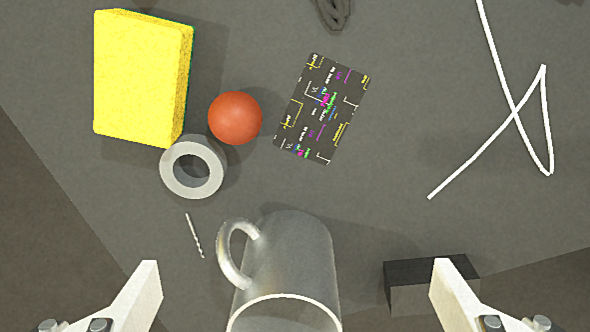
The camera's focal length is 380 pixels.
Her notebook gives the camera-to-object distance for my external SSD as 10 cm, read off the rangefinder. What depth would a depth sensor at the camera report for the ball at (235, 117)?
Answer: I'd estimate 28 cm.
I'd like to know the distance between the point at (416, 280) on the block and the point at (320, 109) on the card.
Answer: It comes to 18.4 cm.
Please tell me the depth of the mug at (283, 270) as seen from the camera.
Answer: Around 28.2 cm.
